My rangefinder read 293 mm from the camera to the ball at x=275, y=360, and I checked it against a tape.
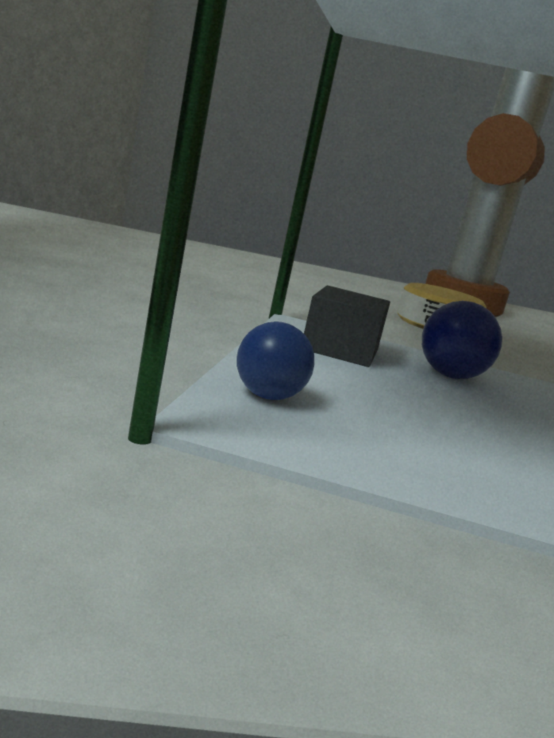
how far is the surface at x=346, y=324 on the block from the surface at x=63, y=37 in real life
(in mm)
3216
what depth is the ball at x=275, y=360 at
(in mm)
293
